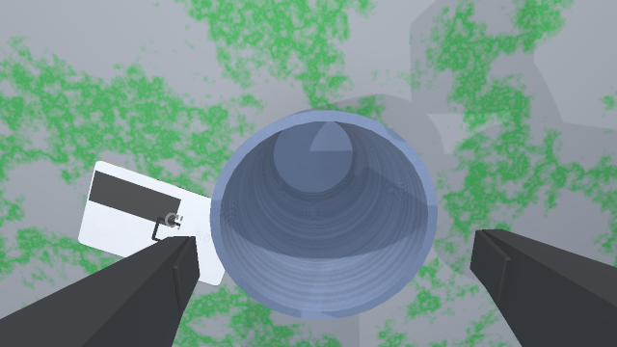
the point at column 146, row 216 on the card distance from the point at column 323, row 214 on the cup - 4.1 inches
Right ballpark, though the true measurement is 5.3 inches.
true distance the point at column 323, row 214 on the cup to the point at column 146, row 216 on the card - 5.3 inches
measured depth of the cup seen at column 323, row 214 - 8.9 inches
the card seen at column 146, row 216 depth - 10.3 inches
